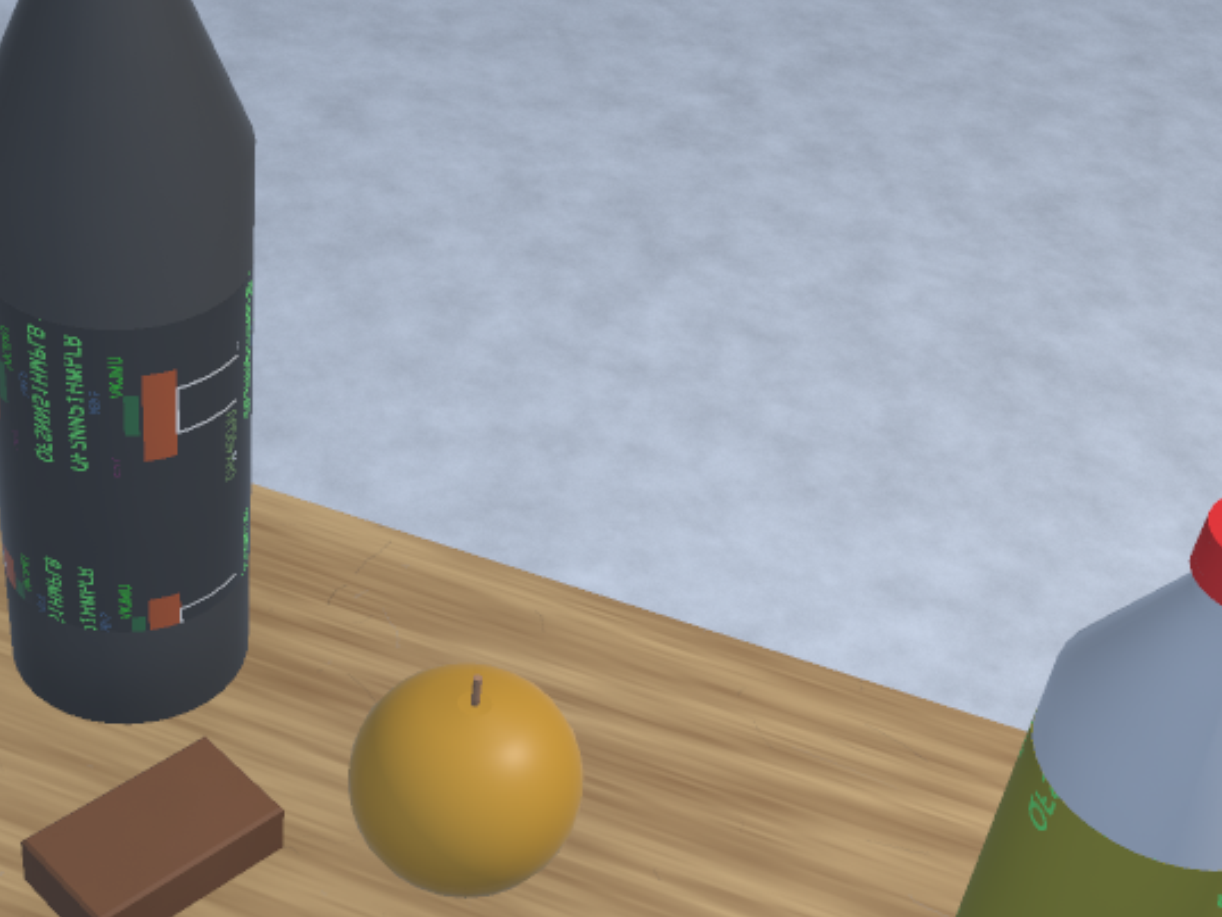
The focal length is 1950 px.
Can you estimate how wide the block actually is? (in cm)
4

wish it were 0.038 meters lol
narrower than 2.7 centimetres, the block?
No.

